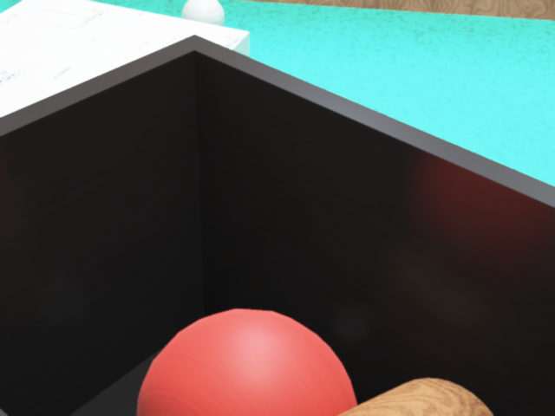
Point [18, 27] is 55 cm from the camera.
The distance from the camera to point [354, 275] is 31.2 cm.
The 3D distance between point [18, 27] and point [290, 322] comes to 38.5 cm.
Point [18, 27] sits 55 cm from the camera.
